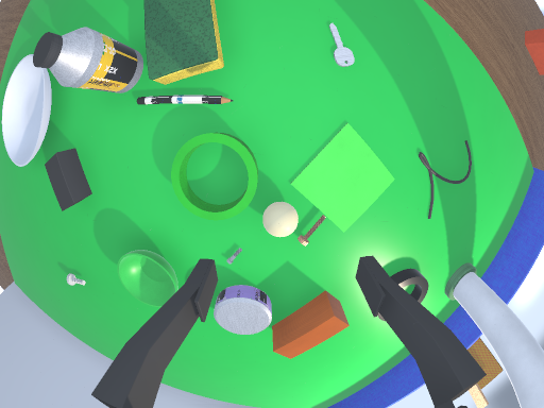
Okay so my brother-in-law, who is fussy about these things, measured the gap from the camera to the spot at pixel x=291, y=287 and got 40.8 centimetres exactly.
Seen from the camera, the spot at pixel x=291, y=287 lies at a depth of 40.8 centimetres.
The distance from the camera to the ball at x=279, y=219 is 30 centimetres.
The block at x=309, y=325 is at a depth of 37.1 centimetres.
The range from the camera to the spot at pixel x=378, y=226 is 36.9 centimetres.
